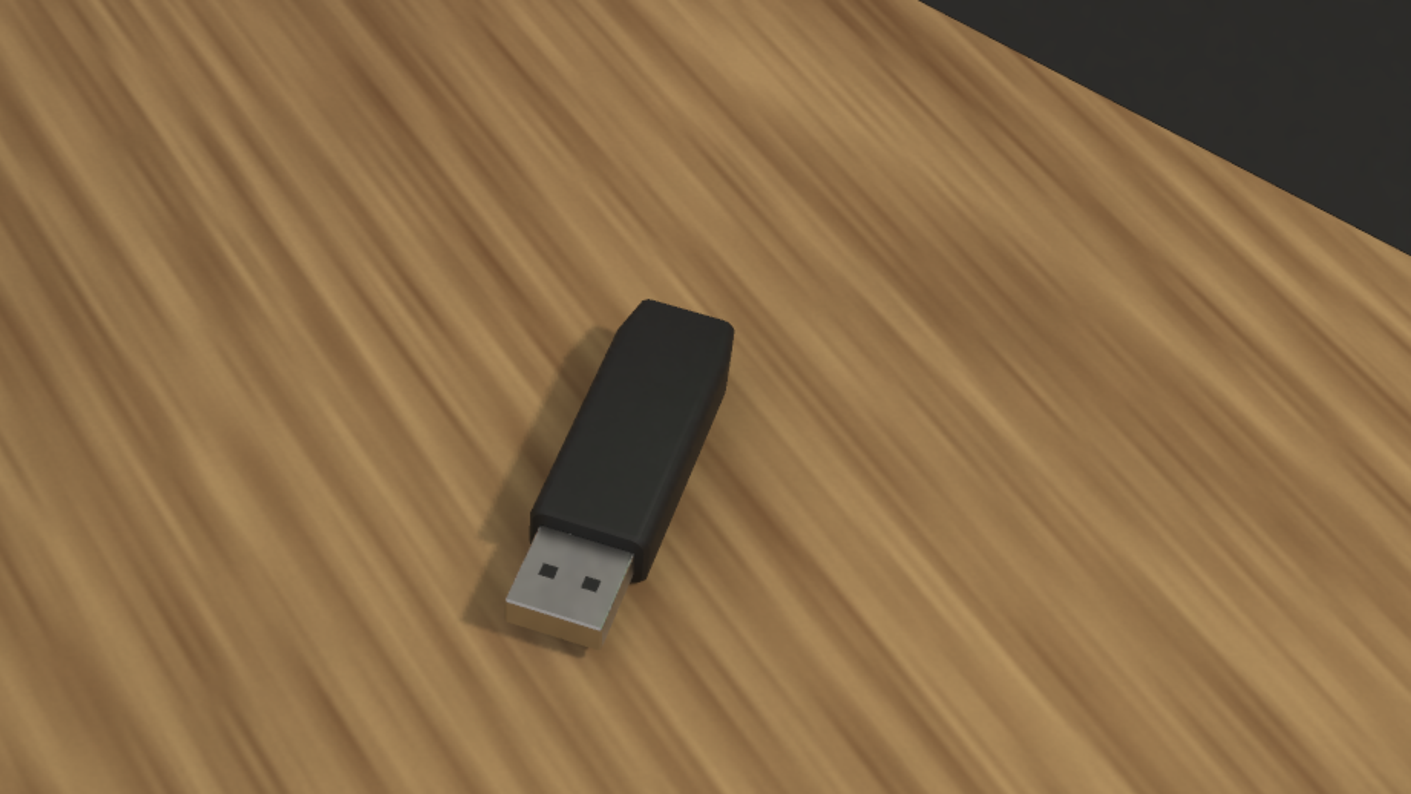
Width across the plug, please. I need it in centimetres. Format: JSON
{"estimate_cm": 1.6}
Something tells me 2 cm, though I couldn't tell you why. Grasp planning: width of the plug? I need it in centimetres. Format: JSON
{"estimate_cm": 1.6}
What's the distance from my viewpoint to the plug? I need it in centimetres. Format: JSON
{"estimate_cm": 25.8}
